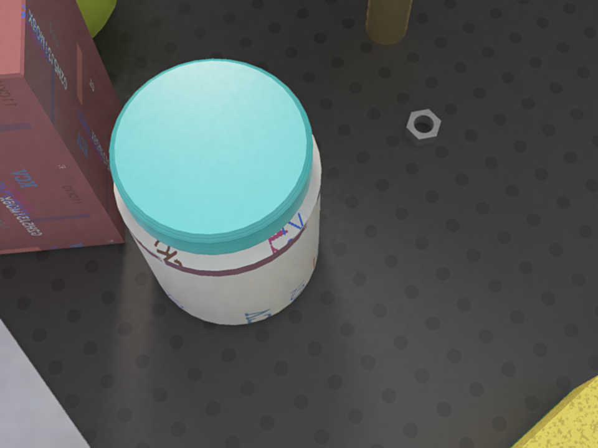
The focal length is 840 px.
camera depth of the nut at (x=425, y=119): 14 in
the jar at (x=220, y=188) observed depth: 10 in
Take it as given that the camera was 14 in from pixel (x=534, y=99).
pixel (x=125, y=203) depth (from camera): 10 in
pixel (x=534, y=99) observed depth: 14 in
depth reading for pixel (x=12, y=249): 13 in
